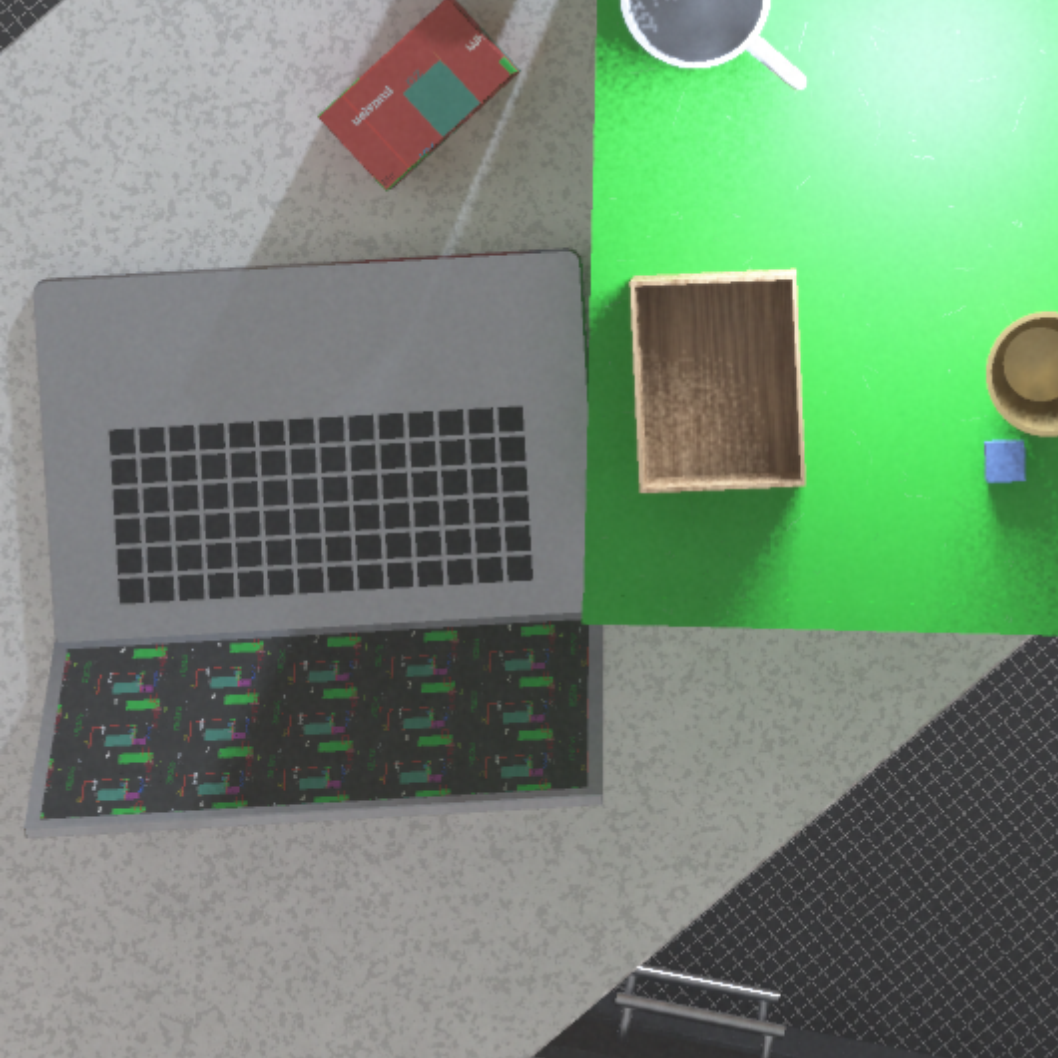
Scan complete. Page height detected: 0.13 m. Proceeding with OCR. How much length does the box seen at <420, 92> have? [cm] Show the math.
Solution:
Distance from the camera ≈ 359.6 cm
Endpoints: (352, 155), (486, 32)
Size in pixels = √((486 - 352)² + (155 - 32)²) = 182 px
Focal length ≈ 5770 px
True size = distance from the camera × size in pixels / focal length = 359.6 × 182 / 5770 = 11.3 cm
